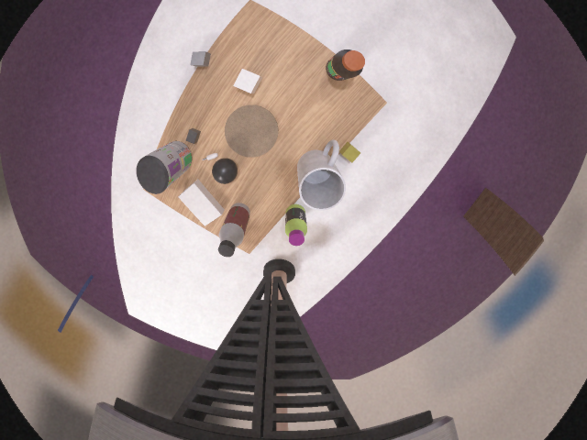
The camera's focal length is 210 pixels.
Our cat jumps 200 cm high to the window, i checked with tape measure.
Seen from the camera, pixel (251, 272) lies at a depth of 58.4 cm.
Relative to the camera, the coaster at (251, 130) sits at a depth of 36.3 cm.
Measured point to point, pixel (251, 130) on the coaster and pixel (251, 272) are 39.4 cm apart.
